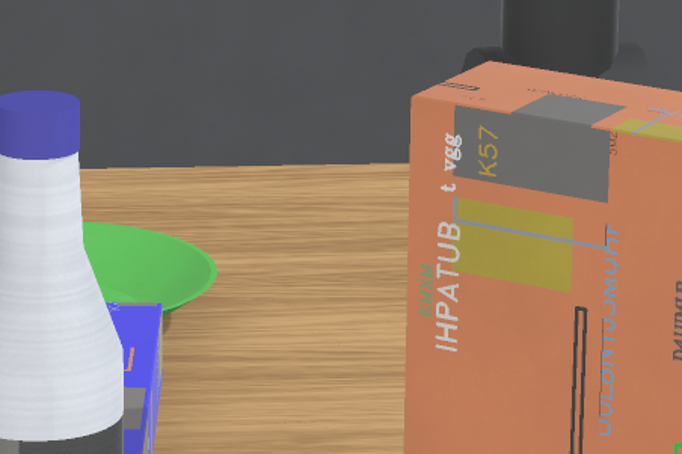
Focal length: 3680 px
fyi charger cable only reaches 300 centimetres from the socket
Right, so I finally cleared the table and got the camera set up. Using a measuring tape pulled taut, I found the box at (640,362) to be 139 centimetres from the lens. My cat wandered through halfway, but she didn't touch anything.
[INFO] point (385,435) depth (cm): 164
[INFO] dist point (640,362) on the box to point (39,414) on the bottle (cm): 24
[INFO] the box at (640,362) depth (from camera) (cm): 139
